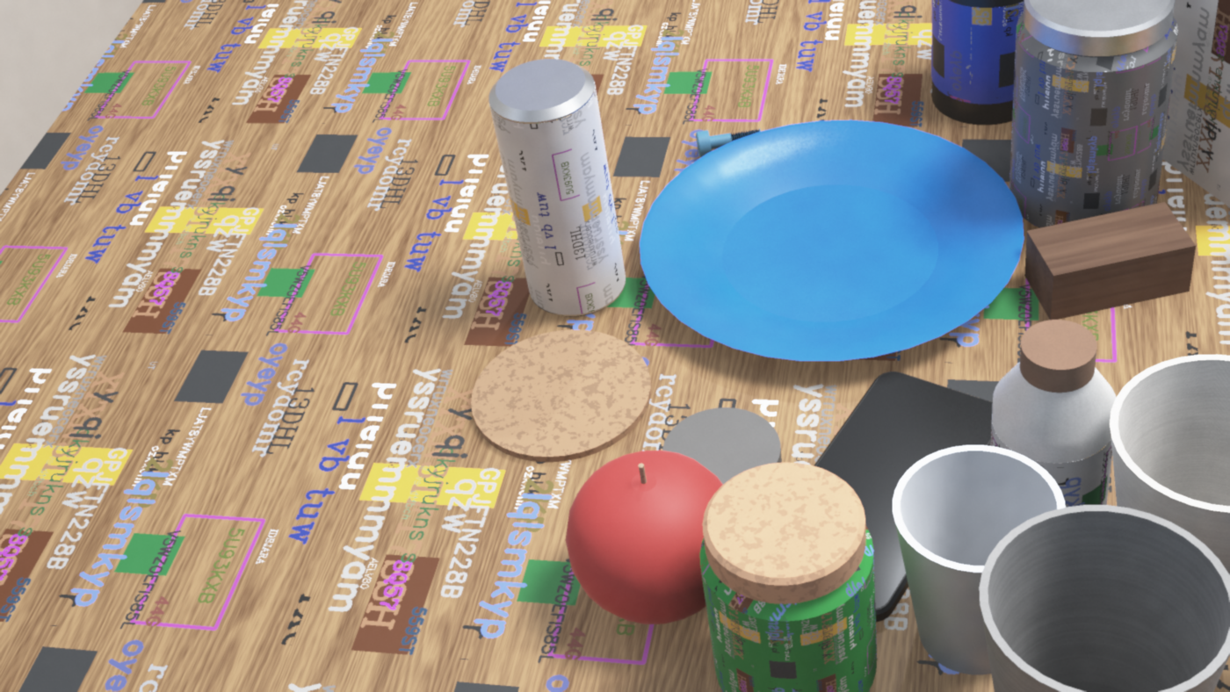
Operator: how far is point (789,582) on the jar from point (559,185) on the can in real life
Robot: About 0.283 meters.
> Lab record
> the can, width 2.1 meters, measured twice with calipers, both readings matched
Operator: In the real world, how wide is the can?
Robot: It looks closer to 0.052 meters, so I'd double-check that 2.1 meters.
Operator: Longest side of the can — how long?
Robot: 0.139 meters.
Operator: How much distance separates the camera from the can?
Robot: 0.82 meters or so.
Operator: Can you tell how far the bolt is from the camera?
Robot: The camera is 0.968 meters from the bolt.
